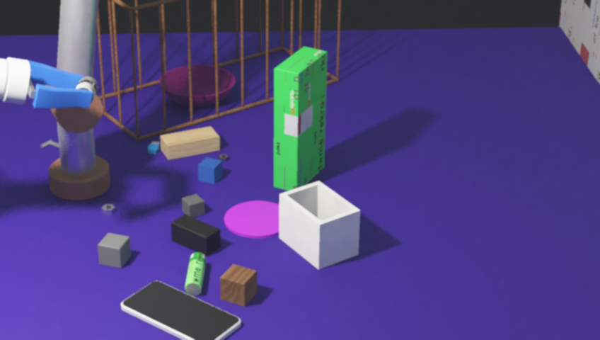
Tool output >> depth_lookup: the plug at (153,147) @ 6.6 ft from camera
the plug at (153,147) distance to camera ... 6.6 ft
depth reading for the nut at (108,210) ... 6 ft
